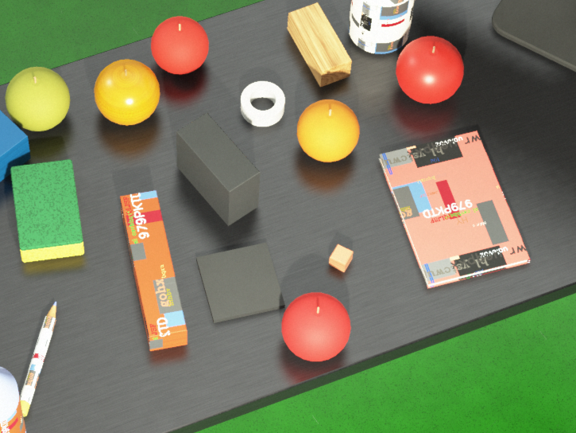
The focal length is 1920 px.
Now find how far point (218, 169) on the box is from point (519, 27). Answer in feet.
roughly 1.5 ft
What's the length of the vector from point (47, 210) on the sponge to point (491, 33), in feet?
roughly 2 ft
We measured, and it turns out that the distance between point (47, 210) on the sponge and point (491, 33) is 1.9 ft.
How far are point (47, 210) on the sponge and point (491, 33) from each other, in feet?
1.9 ft
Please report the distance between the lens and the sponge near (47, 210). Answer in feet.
roughly 6.9 ft
